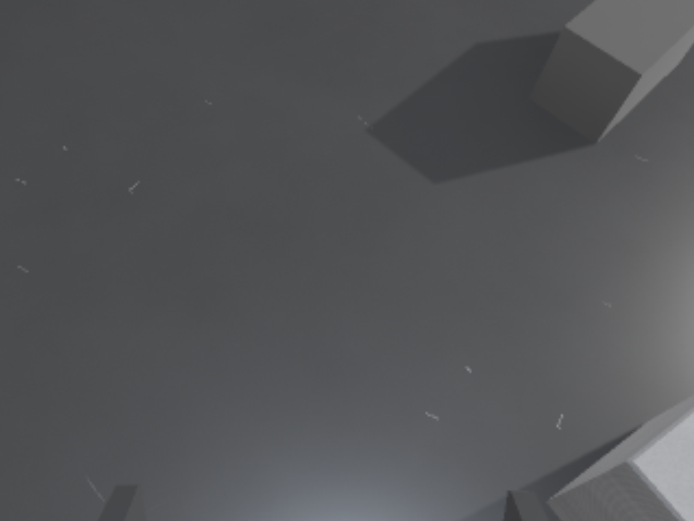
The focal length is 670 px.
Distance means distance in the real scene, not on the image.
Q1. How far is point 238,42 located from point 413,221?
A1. Close to 0.102 m.

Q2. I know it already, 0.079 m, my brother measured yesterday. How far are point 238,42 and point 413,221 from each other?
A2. I'll go with the given 0.079 m.

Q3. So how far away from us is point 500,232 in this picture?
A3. 0.178 m from the camera.

